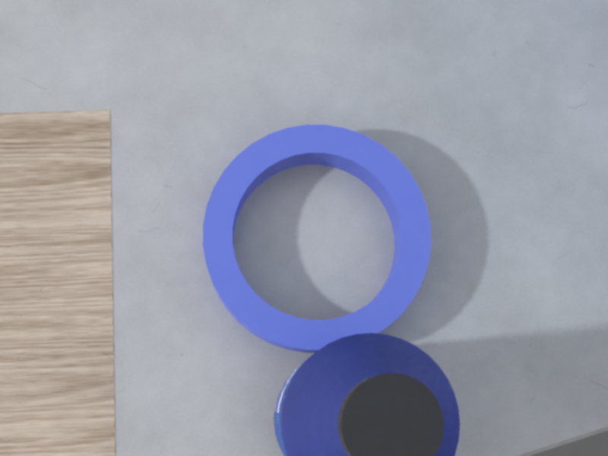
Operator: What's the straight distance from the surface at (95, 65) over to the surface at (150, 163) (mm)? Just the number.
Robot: 55
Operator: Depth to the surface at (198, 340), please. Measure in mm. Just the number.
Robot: 476
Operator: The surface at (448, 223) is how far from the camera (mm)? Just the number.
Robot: 492
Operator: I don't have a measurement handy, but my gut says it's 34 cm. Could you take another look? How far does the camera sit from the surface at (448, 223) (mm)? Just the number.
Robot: 492
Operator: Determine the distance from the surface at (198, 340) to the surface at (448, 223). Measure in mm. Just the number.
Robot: 129
